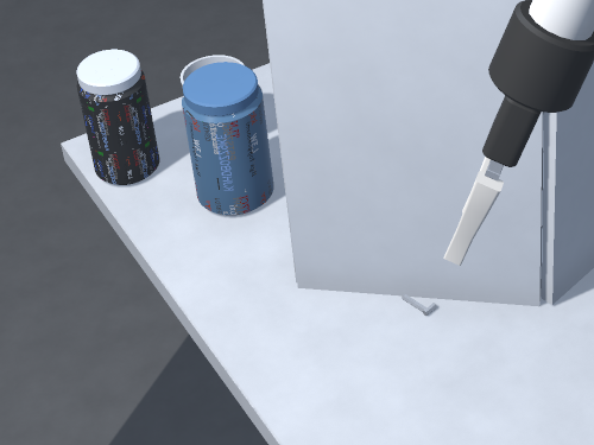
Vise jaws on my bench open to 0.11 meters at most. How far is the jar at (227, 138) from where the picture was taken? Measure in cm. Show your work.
Actual size ≈ 16.3 cm
Edge pixels: (217, 63), (238, 214)
Size in the image = sqrt((238 - 217)^2 + (214 - 63)^2) = 152 px
Focal length ≈ 1500 px
Depth = focal length * actual size / size in the image = 1500 * 16.3 / 152 = 160.9 cm
